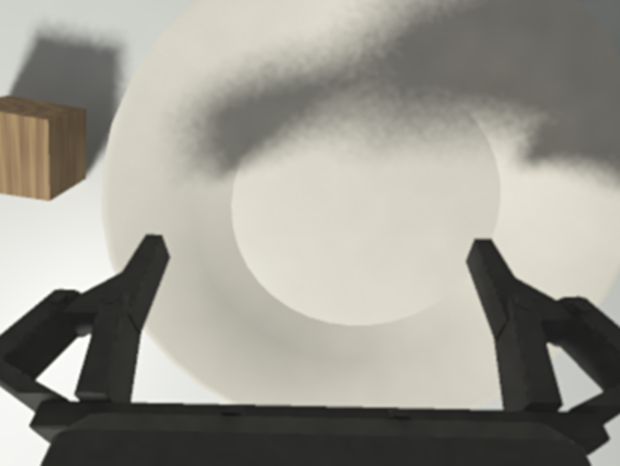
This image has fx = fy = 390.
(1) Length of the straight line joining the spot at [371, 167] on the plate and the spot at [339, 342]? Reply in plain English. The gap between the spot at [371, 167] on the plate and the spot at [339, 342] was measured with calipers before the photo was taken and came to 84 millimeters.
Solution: A straight line from the spot at [371, 167] on the plate to the spot at [339, 342] would be 84 millimeters long.
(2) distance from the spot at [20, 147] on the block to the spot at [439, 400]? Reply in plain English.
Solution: As the crow flies, the spot at [20, 147] on the block to the spot at [439, 400] is 194 millimeters.
